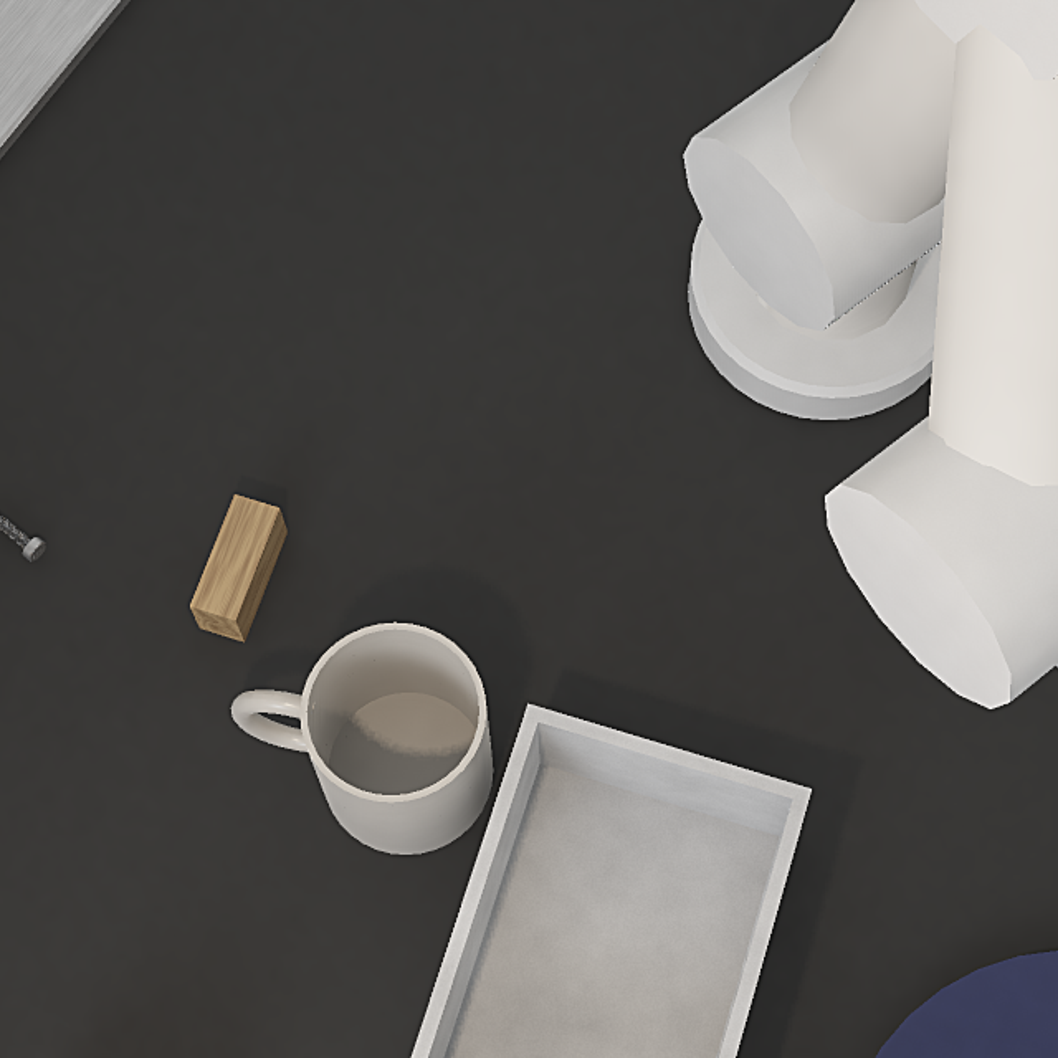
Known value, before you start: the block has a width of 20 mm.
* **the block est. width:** 20 mm
